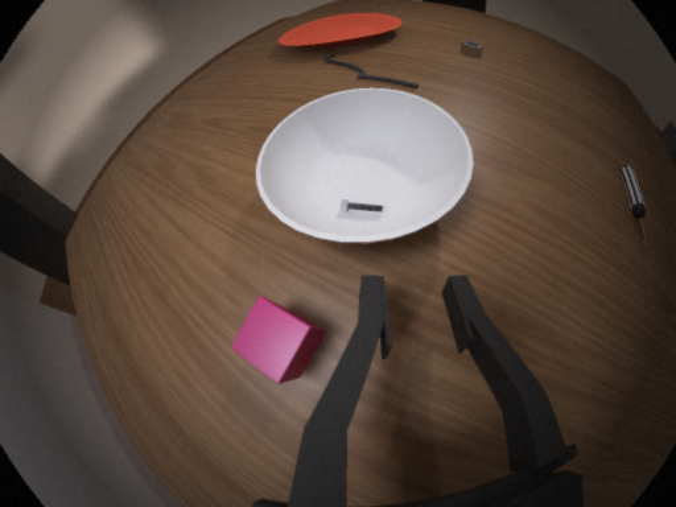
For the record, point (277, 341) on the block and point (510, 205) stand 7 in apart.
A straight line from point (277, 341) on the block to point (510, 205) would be 7 in long.
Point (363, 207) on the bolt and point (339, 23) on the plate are 20 in apart.
